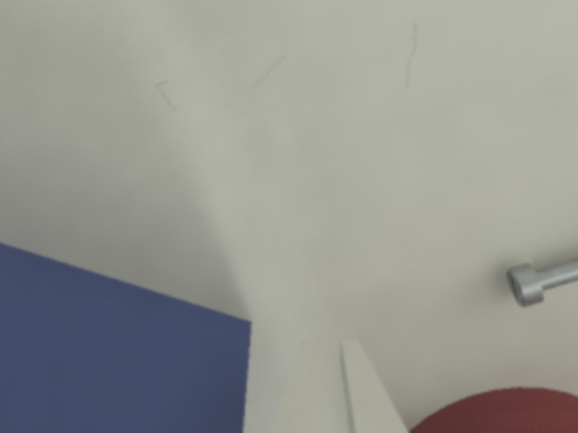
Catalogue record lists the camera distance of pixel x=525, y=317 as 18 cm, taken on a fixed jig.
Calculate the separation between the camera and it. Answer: 18 cm
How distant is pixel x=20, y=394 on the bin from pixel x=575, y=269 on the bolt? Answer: ~14 cm
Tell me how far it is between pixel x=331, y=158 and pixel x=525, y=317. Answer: ~8 cm
